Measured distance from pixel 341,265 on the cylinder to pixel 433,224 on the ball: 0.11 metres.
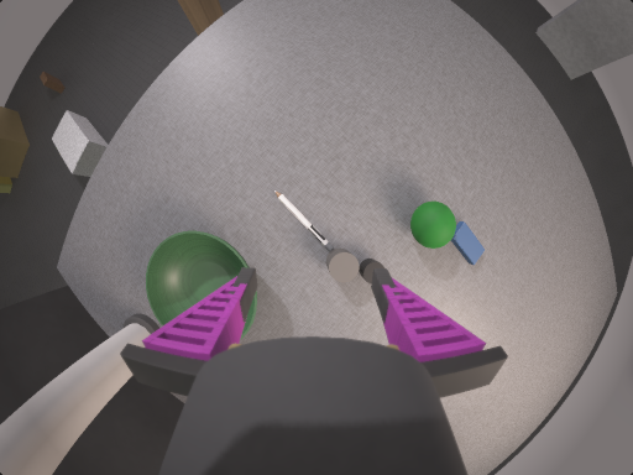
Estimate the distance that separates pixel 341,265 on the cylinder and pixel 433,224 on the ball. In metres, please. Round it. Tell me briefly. It's 0.11 metres, as stated.
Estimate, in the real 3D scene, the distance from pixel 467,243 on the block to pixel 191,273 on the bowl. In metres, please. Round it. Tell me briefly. I get 0.37 metres.
